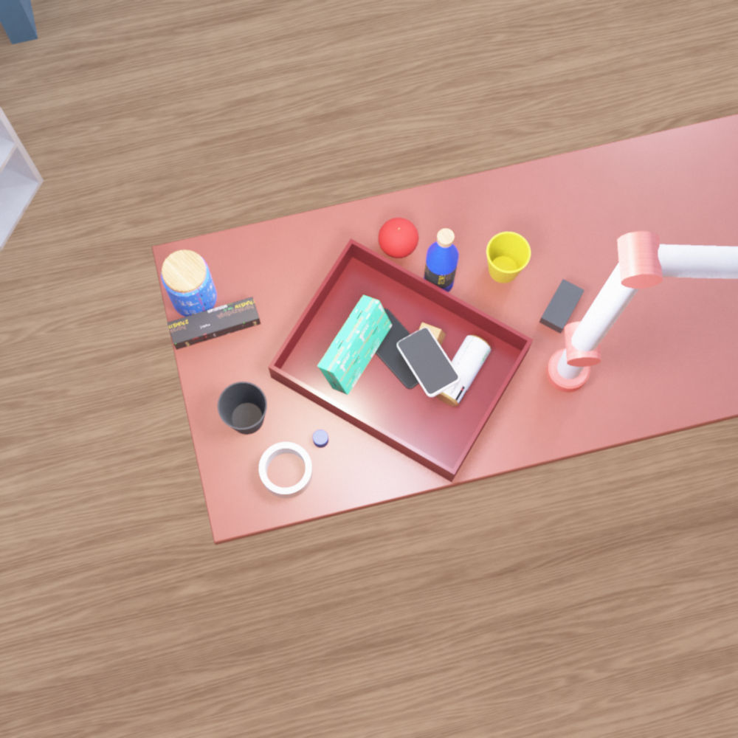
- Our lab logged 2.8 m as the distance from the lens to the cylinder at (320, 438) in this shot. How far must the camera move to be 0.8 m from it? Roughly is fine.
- 2 m
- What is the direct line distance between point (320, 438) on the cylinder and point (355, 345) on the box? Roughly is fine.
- ~0.2 m
